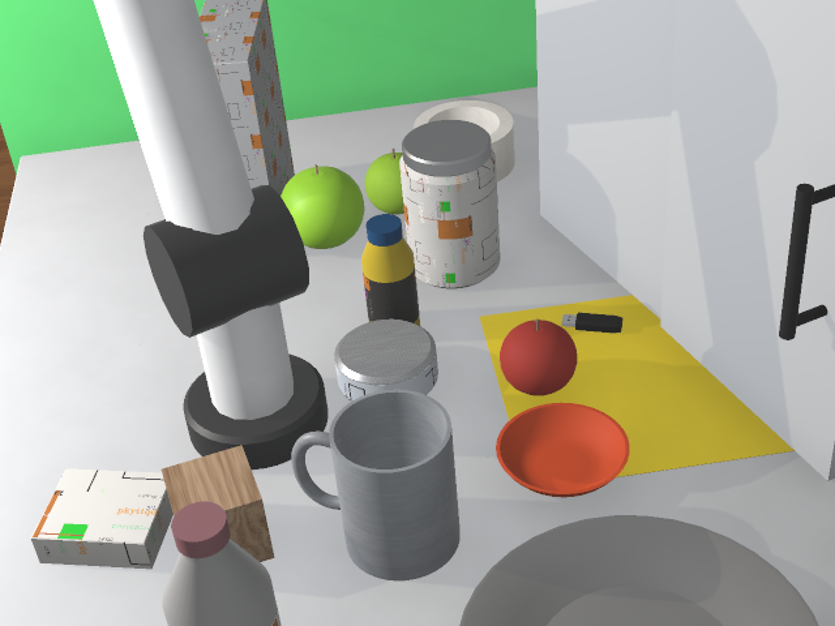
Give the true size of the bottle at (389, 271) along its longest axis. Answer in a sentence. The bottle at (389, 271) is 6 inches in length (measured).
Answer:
Along its longest axis, the bottle at (389, 271) measures 6 inches.
